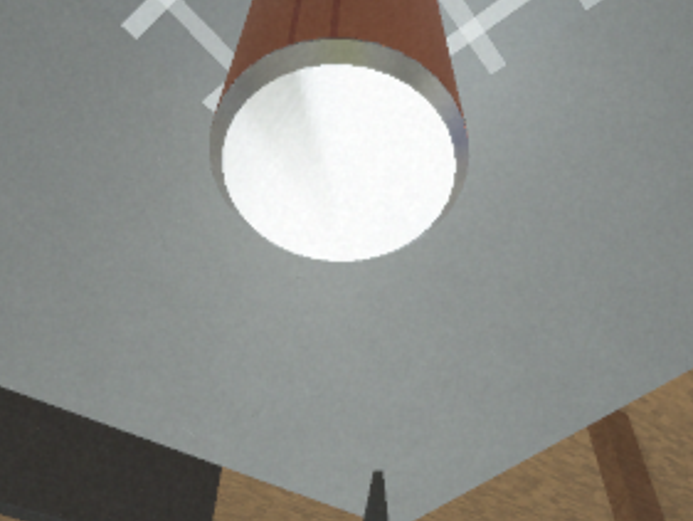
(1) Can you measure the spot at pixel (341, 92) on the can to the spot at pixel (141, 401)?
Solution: 35 cm.
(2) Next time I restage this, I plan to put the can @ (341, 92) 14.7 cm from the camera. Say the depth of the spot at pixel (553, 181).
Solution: 30.8 cm.
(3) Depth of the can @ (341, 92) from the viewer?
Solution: 14.5 cm.
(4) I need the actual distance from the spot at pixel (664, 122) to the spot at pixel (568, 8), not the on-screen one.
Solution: 7.5 cm.
